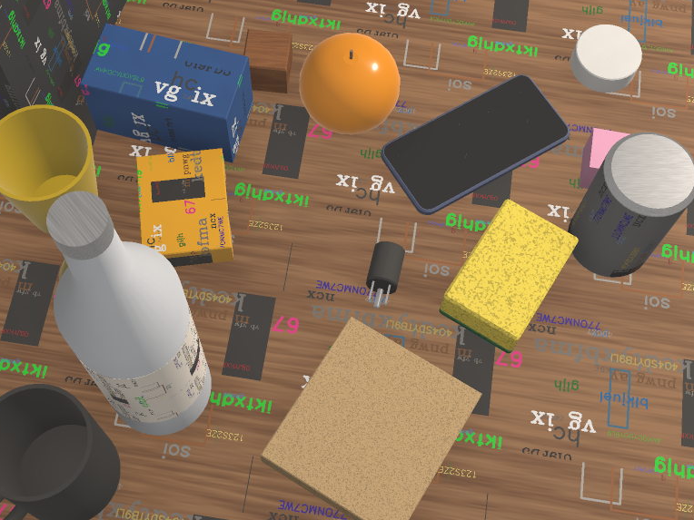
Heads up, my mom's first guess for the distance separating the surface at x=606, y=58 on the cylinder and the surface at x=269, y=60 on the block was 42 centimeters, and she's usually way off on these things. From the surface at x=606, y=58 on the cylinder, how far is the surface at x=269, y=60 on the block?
Close to 28.3 centimeters.
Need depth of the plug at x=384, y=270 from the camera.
It's roughly 79 centimeters from the lens.
